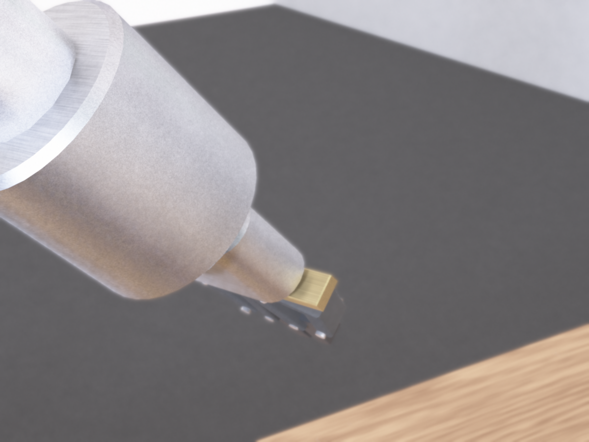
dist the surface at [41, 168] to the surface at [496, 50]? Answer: 3761 mm
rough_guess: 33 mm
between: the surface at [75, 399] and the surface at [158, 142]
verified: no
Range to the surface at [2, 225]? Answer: 2783 mm
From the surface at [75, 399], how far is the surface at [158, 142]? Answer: 1908 mm
